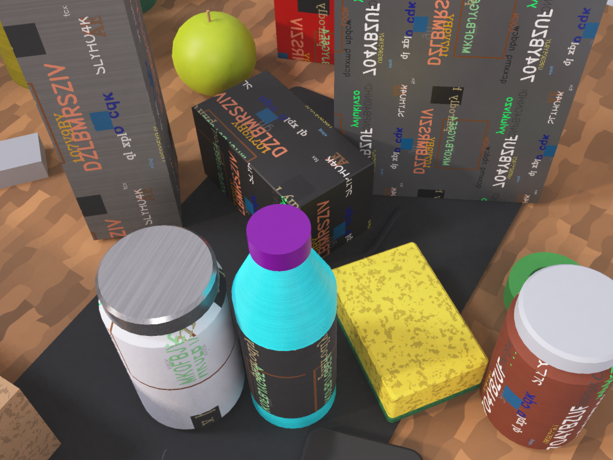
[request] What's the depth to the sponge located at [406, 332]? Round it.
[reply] I'd estimate 44cm.
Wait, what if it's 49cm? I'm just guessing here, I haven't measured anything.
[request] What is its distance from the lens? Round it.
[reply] About 44cm from the camera.
